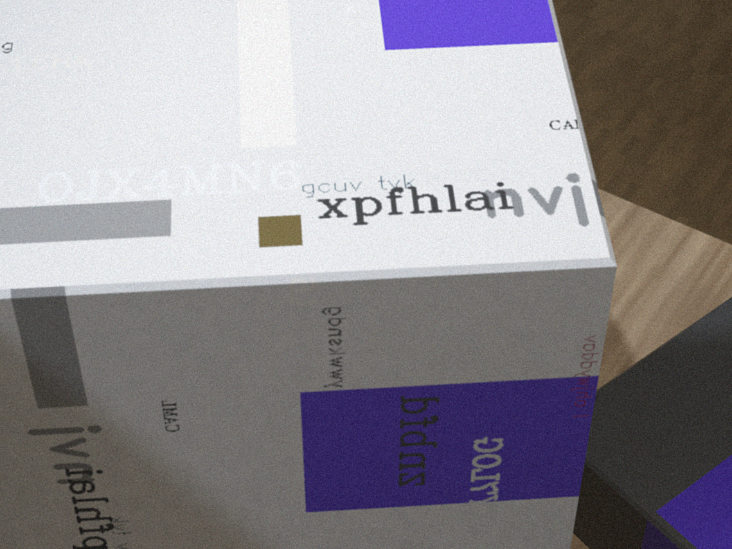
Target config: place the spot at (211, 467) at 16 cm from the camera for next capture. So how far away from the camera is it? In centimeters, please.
21.6 cm.

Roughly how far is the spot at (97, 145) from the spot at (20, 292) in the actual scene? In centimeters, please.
2.6 cm.

